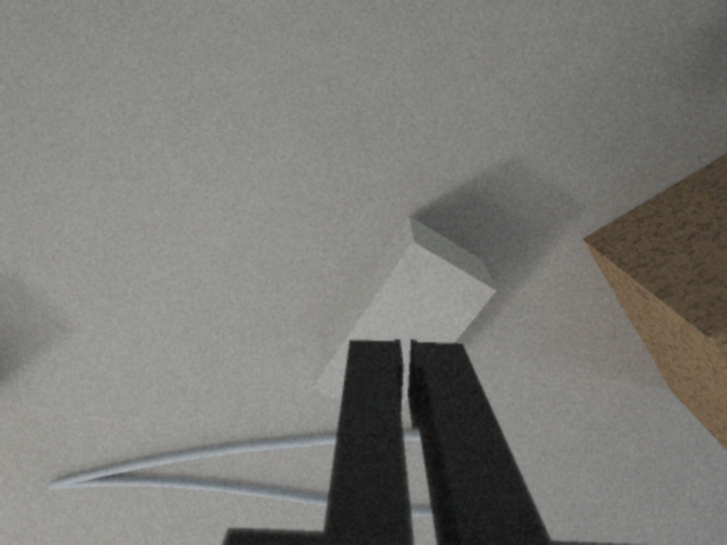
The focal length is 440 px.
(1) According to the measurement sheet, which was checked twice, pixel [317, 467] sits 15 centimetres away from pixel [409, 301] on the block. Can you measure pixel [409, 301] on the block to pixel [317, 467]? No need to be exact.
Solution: 15 centimetres
